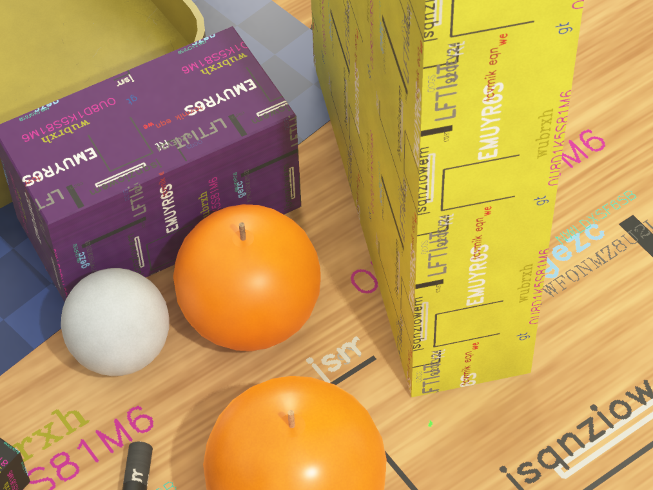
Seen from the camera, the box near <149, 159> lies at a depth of 0.77m.
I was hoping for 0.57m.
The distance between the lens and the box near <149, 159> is 0.77m.
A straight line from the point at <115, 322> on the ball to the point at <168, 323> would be 0.03m long.
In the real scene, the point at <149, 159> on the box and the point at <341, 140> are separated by 0.11m, point to point.
